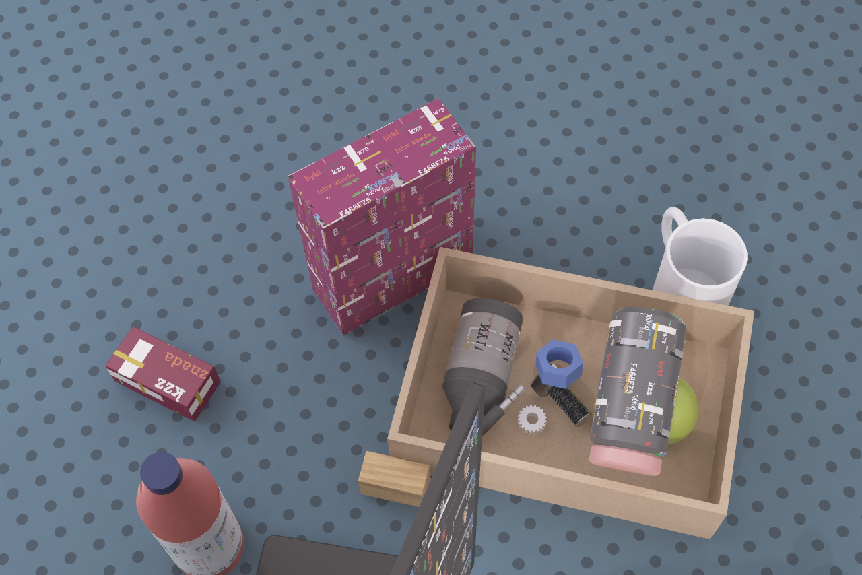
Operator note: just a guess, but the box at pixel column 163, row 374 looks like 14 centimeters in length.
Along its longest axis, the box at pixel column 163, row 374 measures 10 centimeters.
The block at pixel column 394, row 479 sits 109.3 centimeters from the camera.
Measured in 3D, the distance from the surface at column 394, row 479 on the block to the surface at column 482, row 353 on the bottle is 14.1 centimeters.
